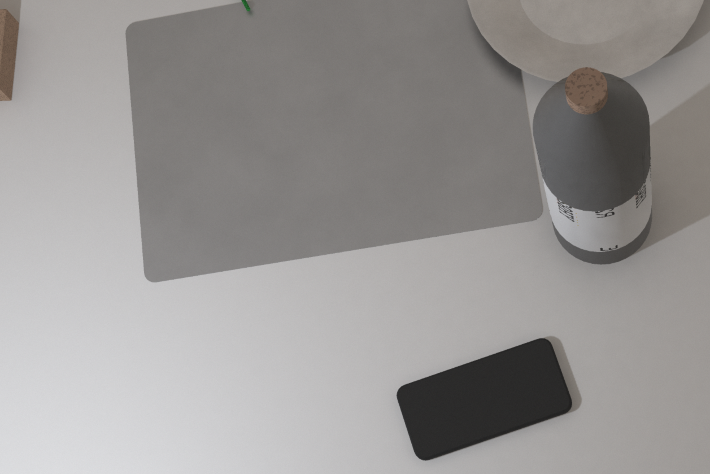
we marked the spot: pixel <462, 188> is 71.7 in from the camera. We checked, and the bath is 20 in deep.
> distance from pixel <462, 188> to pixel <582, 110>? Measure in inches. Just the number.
15.6
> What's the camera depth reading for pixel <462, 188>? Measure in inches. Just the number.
71.7
